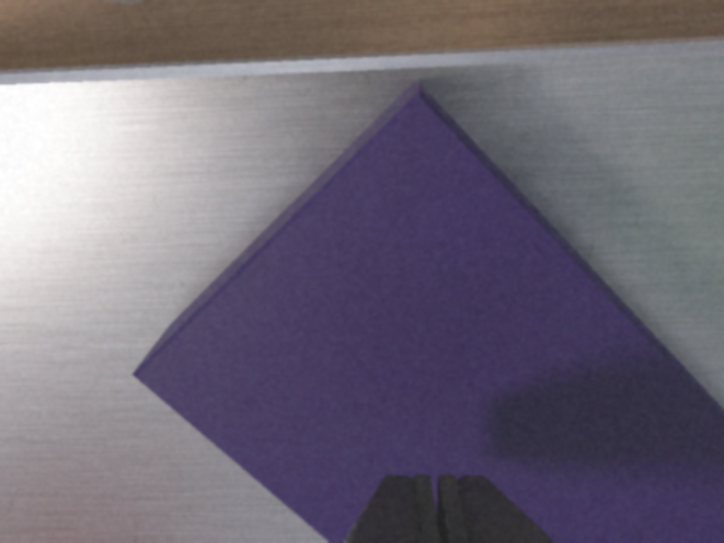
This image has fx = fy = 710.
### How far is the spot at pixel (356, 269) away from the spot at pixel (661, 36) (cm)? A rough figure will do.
Just about 99 cm.

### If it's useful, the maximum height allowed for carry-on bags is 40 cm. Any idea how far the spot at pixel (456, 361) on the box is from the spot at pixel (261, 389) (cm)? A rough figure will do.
Looks like 3 cm.

